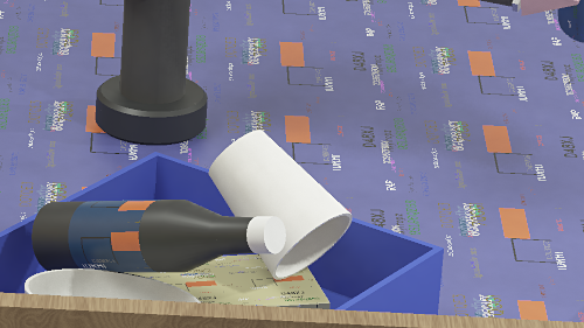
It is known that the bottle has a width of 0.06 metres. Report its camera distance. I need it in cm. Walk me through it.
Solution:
Physical size: about 6.0 cm (as stated)
Endpoints: (158, 200), (158, 272)
Size in pixels = 272 - 200 = 72 px
Focal length: about 3420 px
Depth = focal length * physical size / size in pixels = 3420 * 6.0 / 72 = 285.0 cm
